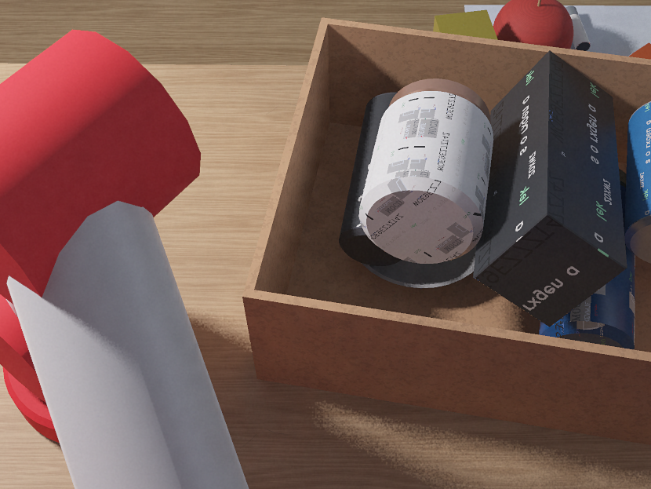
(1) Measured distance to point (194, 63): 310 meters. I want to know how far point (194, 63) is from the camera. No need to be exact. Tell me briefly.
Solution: About 1.88 meters, going by the photo. Is 310 meters a typo?
